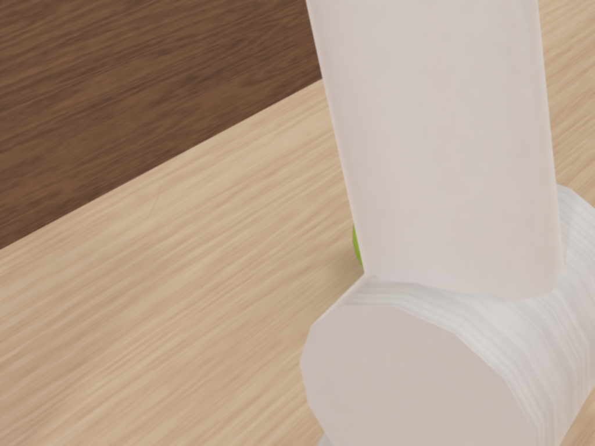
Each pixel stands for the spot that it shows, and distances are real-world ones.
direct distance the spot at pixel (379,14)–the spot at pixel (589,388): 4.8 inches
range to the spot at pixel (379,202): 8.7 inches
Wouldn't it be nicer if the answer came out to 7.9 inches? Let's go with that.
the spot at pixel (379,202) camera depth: 8.7 inches
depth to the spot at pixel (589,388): 9.5 inches
